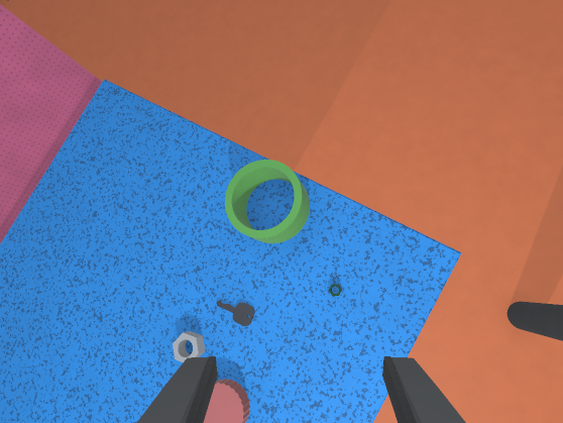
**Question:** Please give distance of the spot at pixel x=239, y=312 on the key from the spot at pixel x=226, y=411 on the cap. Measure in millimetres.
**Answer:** 106 millimetres

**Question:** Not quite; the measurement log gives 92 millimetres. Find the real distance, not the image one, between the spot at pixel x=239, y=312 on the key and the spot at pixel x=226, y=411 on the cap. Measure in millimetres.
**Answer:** 92 millimetres

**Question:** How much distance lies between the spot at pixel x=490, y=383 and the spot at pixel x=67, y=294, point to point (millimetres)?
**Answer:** 1053 millimetres

